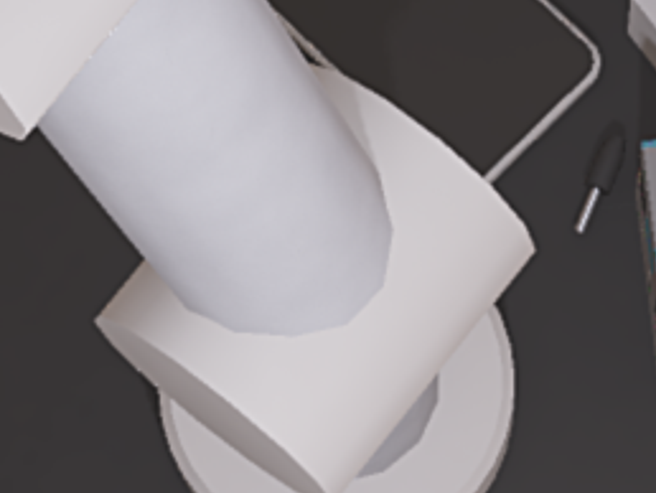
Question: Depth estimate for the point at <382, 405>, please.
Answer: Measured from the camera, the point at <382, 405> is 1.18 m away.

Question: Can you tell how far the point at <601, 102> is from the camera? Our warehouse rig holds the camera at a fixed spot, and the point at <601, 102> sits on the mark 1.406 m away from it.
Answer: The distance from the camera to the point at <601, 102> is 1.406 m.

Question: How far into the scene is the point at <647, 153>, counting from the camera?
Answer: Relative to the camera, the point at <647, 153> sits at a depth of 1.324 m.

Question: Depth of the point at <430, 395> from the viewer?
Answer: Relative to the camera, the point at <430, 395> sits at a depth of 1.314 m.

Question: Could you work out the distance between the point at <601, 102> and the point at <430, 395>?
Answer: From the point at <601, 102> to the point at <430, 395> it is 0.155 m.

